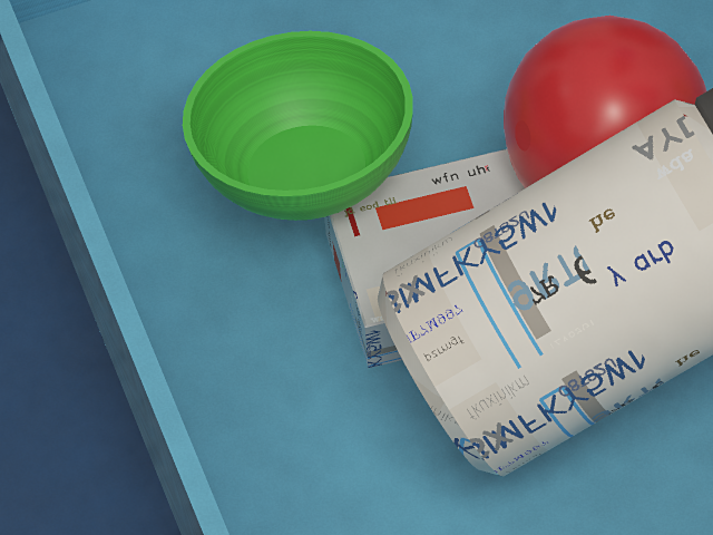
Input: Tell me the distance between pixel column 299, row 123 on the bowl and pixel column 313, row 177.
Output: About 3 cm
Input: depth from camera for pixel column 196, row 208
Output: About 114.7 cm
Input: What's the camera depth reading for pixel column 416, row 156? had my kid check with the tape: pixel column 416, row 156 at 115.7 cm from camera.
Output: 115.7 cm
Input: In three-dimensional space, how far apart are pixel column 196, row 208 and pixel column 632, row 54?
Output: About 19.6 cm
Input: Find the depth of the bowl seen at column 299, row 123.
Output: About 113.2 cm
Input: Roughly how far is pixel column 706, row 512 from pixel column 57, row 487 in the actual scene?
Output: About 24.4 cm
